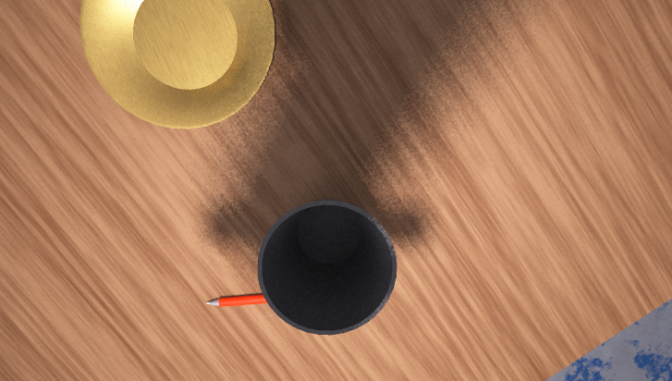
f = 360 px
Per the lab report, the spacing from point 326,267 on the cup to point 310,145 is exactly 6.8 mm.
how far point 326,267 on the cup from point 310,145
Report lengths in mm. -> 6.8 mm can't be right. It looks like about 111 mm.
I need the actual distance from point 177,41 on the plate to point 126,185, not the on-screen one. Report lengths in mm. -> approx. 136 mm
